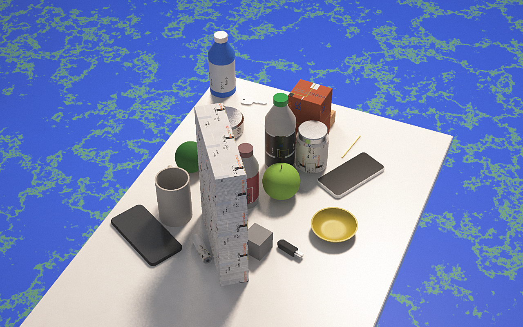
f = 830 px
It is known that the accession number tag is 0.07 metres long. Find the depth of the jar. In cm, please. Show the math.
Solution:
Real span: about 11.0 cm
Edge pixels: (310, 173), (313, 120)
Apparent span = sqrt((313 - 310)^2 + (173 - 120)^2) = 53 px
Depth = focal length * real span / apparent span = 830 * 11.0 / 53 = 172.3 cm
